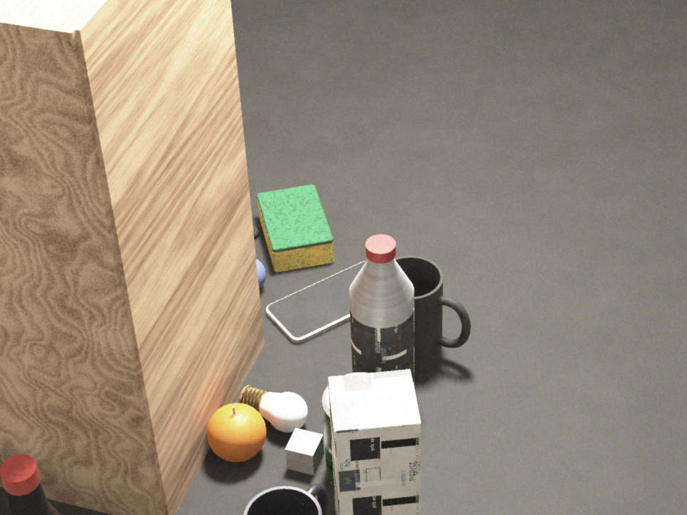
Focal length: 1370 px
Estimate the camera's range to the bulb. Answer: 1.43 meters
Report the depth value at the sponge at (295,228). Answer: 1.65 meters
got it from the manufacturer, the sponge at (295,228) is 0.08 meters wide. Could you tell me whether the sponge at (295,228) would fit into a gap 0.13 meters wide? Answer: yes
